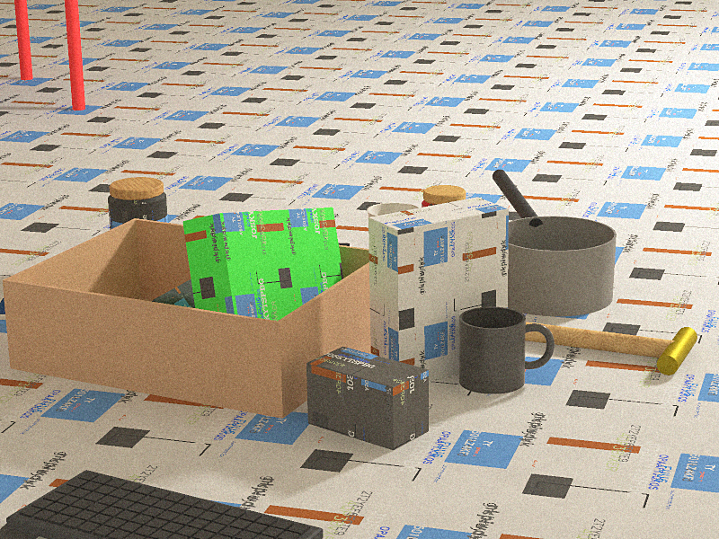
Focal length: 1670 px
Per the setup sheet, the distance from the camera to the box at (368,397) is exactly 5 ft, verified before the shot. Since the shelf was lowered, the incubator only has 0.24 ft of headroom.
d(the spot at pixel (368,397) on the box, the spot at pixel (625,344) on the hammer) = 1 ft
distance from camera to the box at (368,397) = 5 ft
